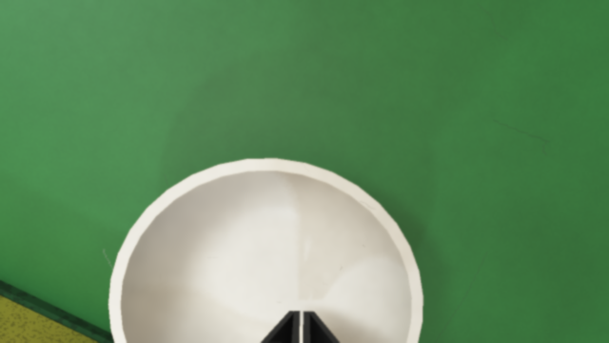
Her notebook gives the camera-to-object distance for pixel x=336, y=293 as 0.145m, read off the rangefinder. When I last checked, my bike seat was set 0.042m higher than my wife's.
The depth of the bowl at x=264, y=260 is 0.143m.
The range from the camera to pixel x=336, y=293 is 0.145m.
